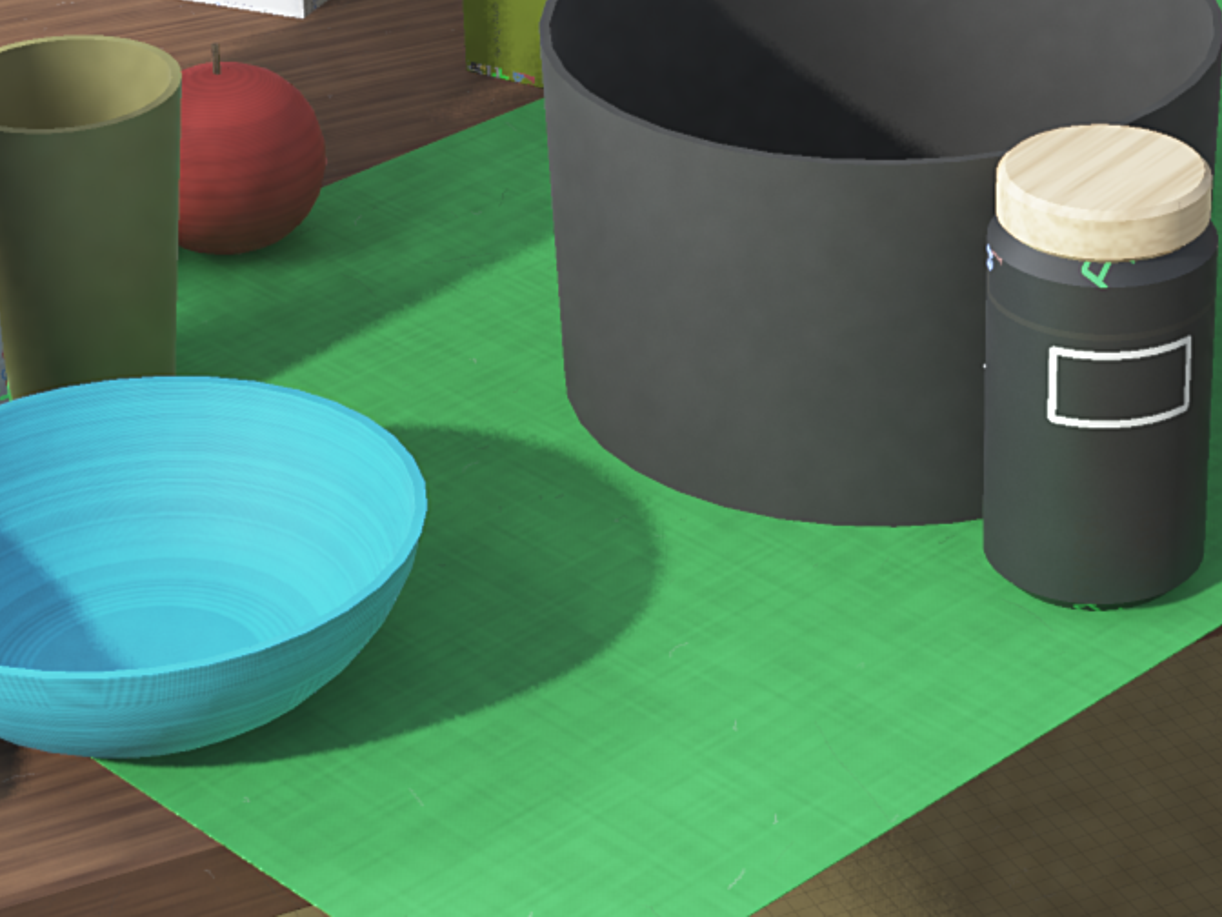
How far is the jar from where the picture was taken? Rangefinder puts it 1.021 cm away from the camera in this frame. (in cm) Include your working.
1.021 cm can't be right, so I'll go by the picture.
True span ≈ 13.1 cm
Endpoints: (1097, 610), (1103, 126)
Span in pixels = √((1103 - 1097)² + (610 - 126)²) = 484 px
Focal length ≈ 3800 px
Depth = focal length × true span / span in pixels = 3800 × 13.1 / 484 = 102.9 cm
